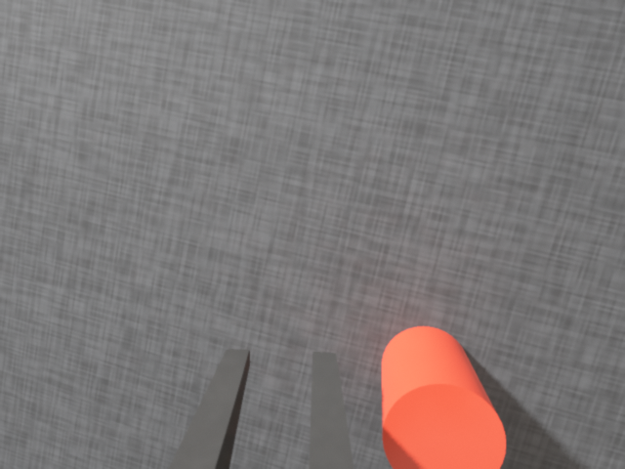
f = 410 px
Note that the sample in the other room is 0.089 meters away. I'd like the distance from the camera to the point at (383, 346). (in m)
0.16
